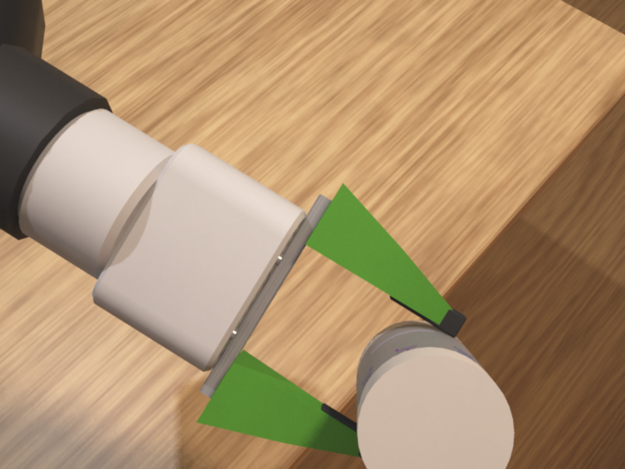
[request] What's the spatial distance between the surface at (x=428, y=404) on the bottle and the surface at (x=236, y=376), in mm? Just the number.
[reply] 83
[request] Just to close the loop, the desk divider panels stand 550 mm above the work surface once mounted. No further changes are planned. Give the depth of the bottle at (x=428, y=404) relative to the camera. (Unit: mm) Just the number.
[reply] 242
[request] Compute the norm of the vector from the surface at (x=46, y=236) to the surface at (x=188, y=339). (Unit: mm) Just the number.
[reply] 68
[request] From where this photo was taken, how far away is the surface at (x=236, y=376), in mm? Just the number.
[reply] 290
